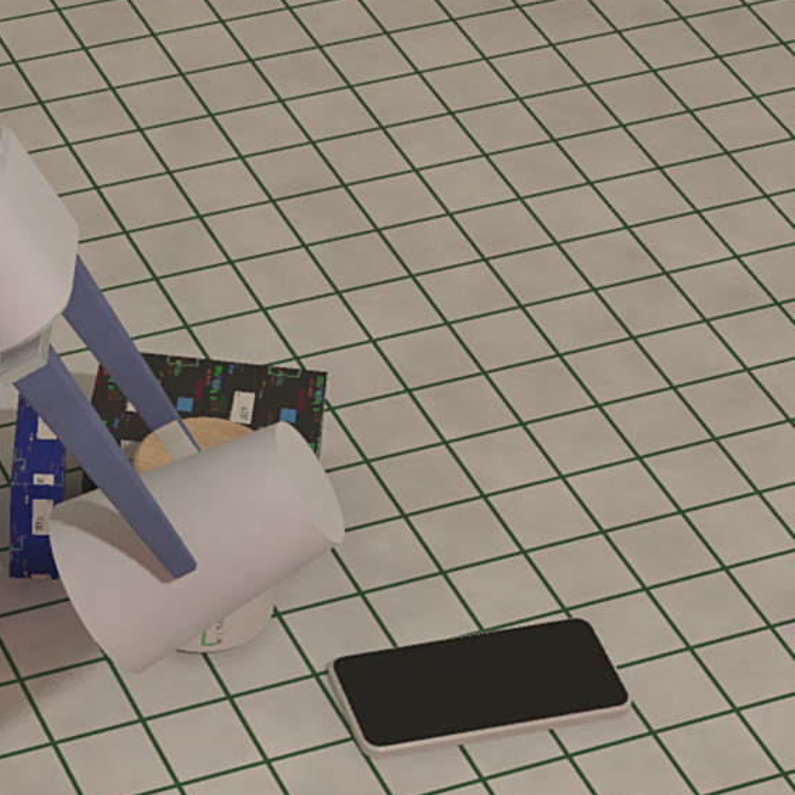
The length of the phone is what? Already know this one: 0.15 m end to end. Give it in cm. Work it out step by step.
Actual span = 15.0 cm (your figure)
No estimate is needed, so the answer is 15.0 cm.
